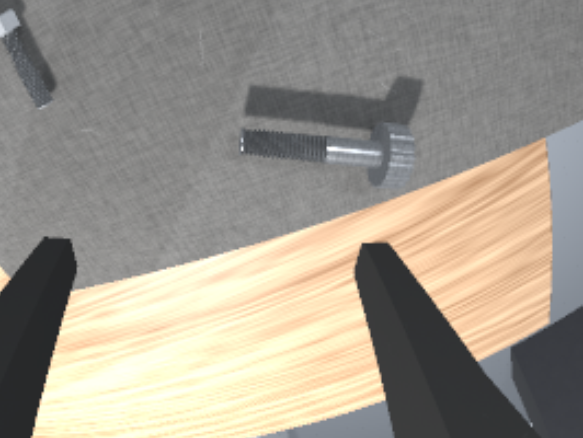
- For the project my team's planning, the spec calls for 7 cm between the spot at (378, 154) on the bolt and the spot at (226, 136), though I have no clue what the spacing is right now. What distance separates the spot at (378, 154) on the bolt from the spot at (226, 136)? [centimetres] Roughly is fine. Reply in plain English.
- Approximately 9 cm.
